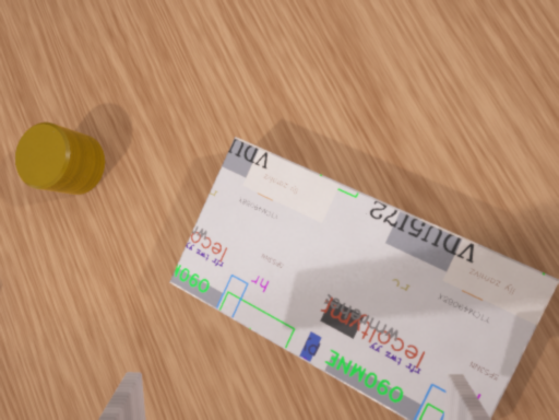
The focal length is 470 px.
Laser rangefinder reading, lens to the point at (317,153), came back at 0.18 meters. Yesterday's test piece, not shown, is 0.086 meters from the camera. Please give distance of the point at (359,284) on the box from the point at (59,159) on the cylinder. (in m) 0.126 meters
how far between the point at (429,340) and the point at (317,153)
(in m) 0.078 meters
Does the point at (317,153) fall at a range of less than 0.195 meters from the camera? yep
